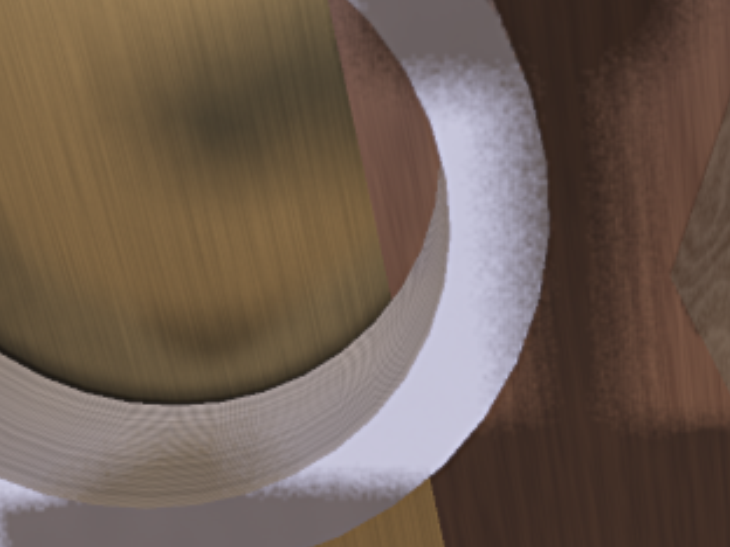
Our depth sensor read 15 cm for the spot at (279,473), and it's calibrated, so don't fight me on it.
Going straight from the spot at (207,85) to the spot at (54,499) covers 6 cm.
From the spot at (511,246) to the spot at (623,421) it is 5 cm.
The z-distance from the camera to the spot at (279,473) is 15 cm.
